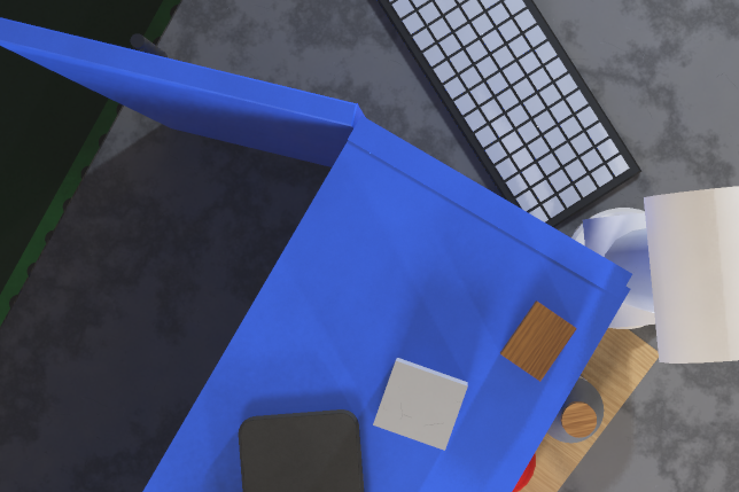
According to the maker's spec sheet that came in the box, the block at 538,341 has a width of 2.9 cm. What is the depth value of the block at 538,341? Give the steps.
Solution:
Actual size = 2.9 cm (your figure)
Edge pixels: (517, 326), (558, 354)
Size in the image = √((558 - 517)² + (354 - 326)²) = 50 px
Focal length ≈ 1600 px
Distance = focal length · actual size / size in the image = 1600 · 2.9 / 50 = 92.8 cm
